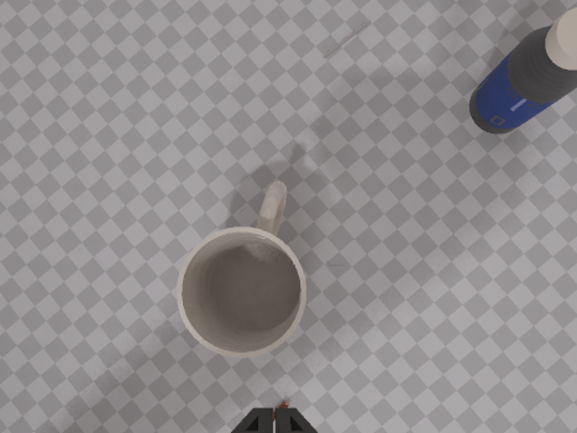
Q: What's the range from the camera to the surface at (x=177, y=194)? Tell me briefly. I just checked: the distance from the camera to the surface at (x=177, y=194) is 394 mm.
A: 394 mm.
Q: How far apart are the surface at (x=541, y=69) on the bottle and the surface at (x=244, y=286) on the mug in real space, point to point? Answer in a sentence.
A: It comes to 236 mm.
